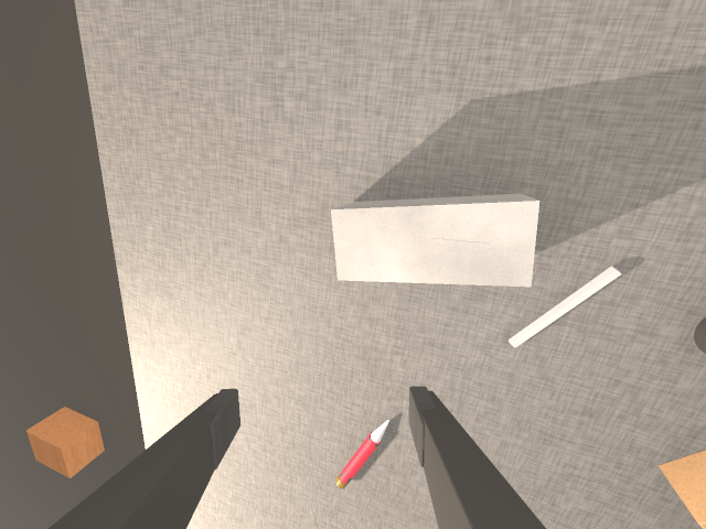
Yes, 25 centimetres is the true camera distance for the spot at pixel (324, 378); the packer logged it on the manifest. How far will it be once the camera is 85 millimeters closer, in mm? 165 millimeters
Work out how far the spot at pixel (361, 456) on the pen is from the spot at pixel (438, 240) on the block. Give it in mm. around 201 millimeters
